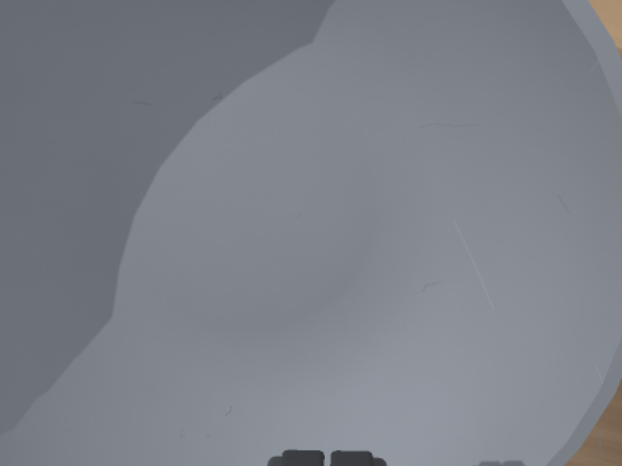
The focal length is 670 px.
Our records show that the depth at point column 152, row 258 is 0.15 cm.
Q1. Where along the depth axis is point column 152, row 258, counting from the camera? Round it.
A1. That 0.15 cm doesn't fit this picture. I'd estimate 0.15 m.

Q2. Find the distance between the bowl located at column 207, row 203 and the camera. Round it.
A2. 0.15 m, roughly.

